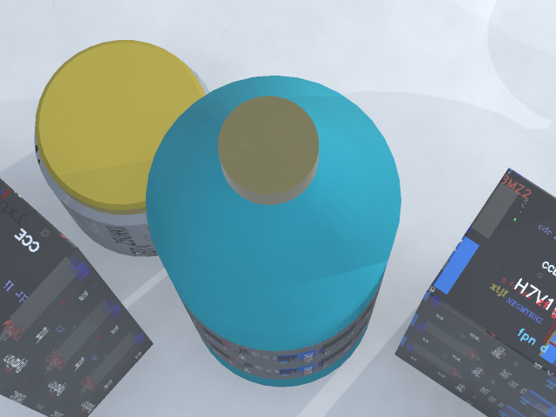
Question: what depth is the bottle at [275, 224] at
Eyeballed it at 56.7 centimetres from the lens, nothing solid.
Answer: Its depth is about 50.5 centimetres.

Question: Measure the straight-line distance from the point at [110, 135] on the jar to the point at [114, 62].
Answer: It's about 3.3 centimetres.

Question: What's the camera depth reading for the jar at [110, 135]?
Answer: The camera is 69 centimetres from the jar at [110, 135].

